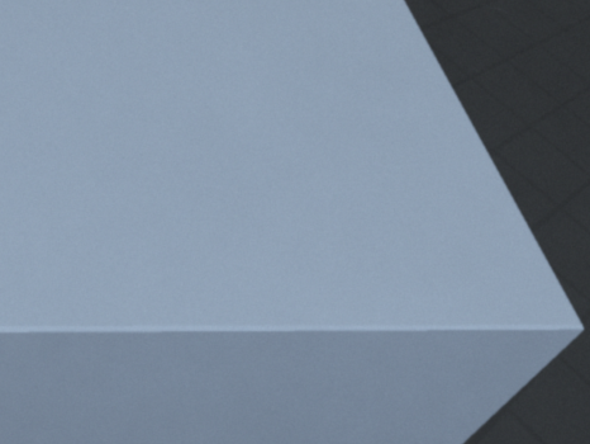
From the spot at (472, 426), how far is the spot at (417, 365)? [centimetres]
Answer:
5.1 centimetres
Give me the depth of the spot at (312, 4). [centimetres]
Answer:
26.2 centimetres
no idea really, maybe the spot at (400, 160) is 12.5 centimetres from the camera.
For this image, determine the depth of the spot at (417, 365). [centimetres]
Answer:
20 centimetres
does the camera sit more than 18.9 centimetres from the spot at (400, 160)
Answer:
yes
